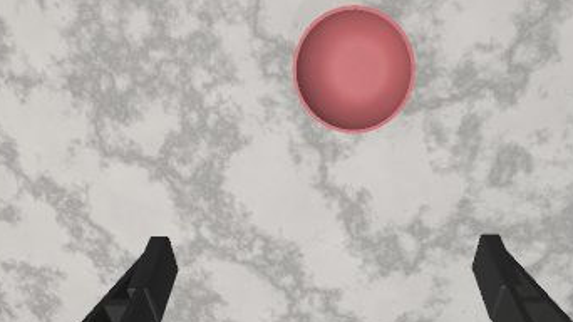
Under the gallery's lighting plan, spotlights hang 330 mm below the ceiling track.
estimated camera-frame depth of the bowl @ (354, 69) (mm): 397
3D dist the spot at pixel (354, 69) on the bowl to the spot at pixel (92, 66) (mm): 256
